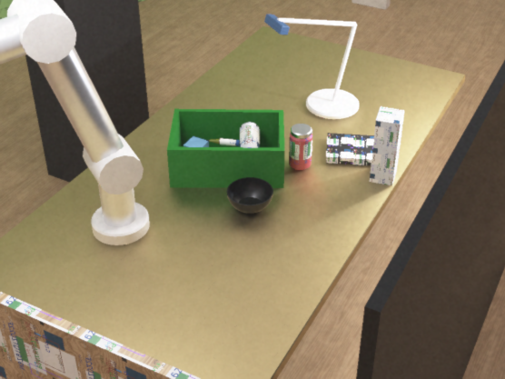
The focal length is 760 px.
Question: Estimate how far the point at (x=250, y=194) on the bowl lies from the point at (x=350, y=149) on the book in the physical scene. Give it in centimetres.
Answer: 34cm or so.

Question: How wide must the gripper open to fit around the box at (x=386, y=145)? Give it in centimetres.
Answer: 7cm, roughly.

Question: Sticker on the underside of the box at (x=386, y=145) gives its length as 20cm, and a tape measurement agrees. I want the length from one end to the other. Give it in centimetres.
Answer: It's 20cm long.

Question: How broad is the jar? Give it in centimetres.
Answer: 6cm wide.

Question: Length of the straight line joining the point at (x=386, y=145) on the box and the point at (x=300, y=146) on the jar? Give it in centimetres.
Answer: I get 22cm.

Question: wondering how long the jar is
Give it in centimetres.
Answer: It's 12cm long.

